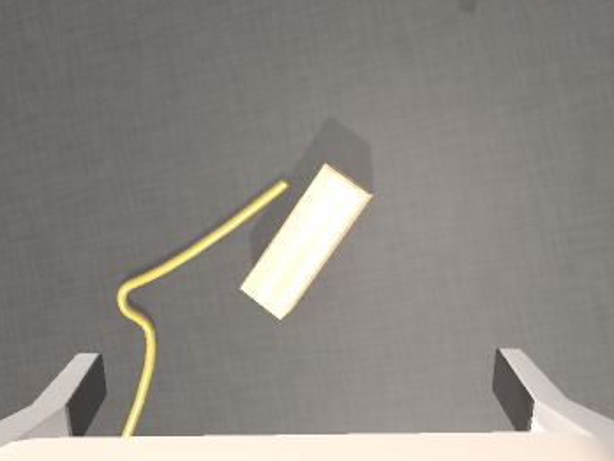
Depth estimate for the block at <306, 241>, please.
9.4 inches
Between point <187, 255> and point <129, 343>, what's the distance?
2.4 inches
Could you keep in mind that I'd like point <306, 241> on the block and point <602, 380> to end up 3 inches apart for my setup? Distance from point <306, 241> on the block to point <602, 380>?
5.6 inches
